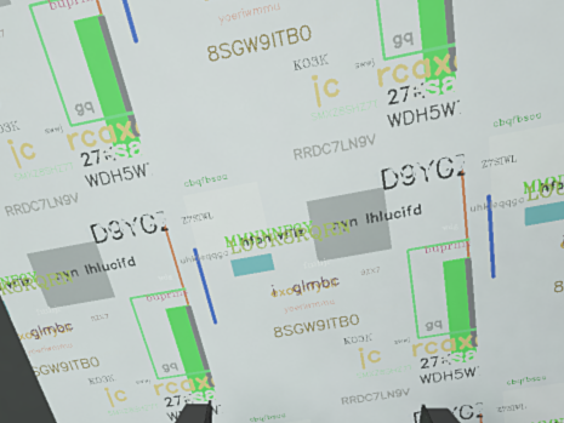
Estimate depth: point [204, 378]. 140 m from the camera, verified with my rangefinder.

It looks closer to 137 millimetres, so I'd double-check that 140 m.

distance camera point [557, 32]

Estimated at 109 millimetres.

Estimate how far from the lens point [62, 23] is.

Somewhere near 108 millimetres.

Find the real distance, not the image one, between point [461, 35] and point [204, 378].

Roughly 98 millimetres.

